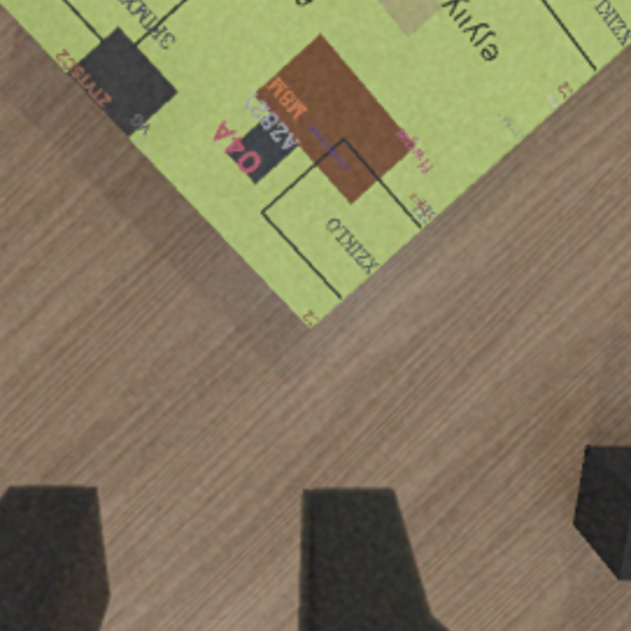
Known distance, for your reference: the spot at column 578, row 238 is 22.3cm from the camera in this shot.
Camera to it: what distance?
22.3cm
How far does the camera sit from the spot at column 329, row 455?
23.3cm
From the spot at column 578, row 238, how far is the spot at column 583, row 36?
6.1cm
